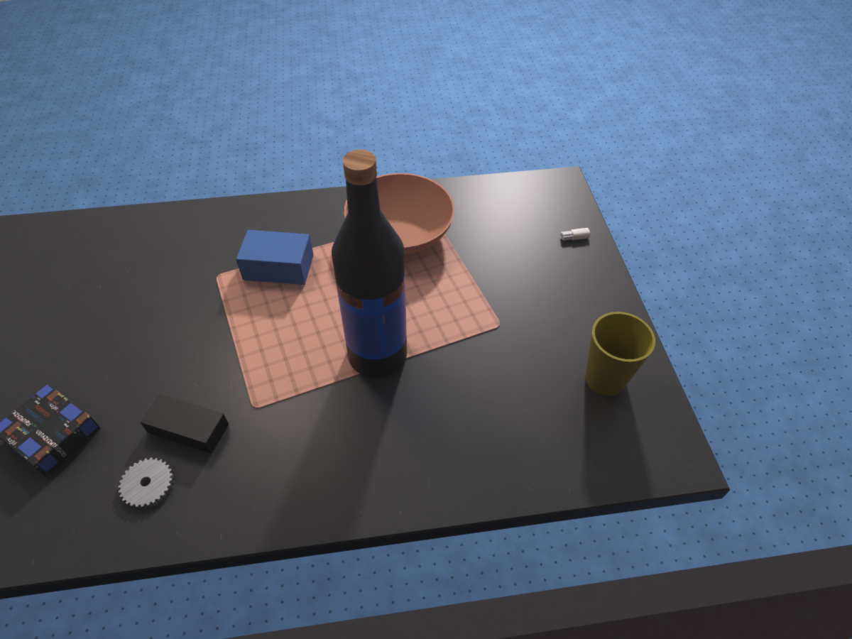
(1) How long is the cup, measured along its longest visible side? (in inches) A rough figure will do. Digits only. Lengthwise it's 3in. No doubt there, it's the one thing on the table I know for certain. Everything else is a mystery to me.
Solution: 3
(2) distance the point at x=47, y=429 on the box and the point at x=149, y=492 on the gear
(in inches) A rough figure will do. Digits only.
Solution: 4
